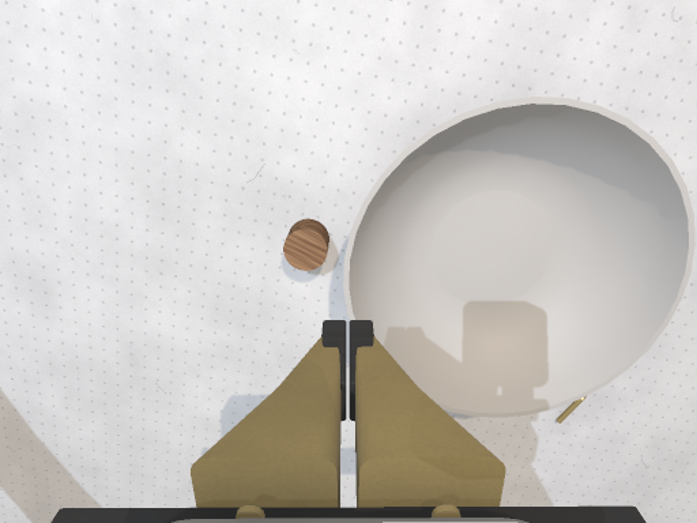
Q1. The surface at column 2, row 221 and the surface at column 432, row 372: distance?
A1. roughly 28 cm

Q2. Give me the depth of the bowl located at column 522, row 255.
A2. roughly 27.8 cm

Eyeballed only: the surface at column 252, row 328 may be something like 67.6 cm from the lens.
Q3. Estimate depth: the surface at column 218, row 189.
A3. roughly 26.9 cm

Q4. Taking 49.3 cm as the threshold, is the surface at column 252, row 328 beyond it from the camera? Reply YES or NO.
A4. NO

